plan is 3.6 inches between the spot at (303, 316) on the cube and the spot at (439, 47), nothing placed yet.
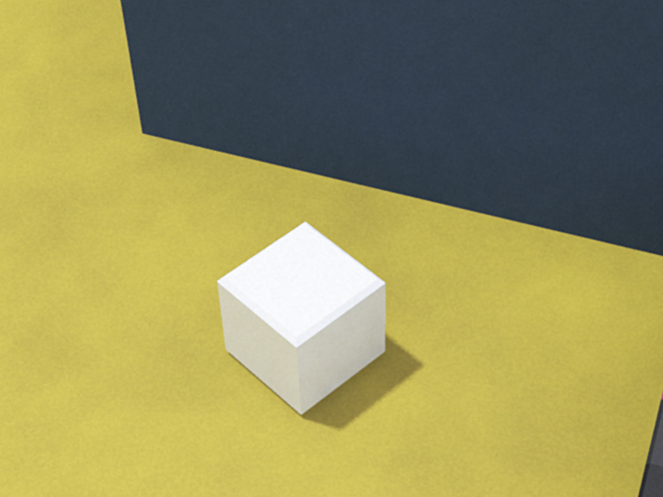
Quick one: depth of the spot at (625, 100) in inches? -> 12.3
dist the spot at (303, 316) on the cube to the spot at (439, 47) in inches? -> 2.7
